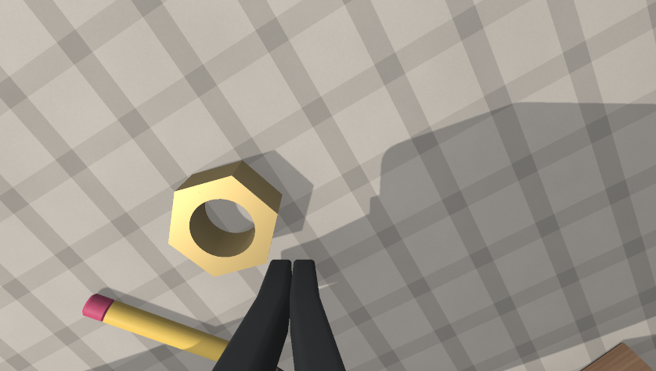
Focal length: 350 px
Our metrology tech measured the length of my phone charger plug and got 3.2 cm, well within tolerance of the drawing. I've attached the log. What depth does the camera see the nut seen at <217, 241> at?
14.9 cm

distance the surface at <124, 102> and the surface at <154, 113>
1.2 cm

